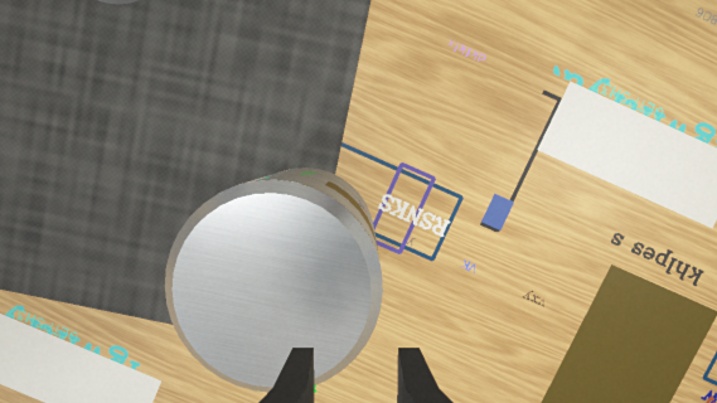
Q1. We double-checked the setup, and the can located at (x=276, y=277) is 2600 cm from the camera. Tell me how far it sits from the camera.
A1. 2600 cm can't be right. It looks like about 16.5 cm.

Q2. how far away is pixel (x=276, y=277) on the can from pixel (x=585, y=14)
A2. 21.4 cm

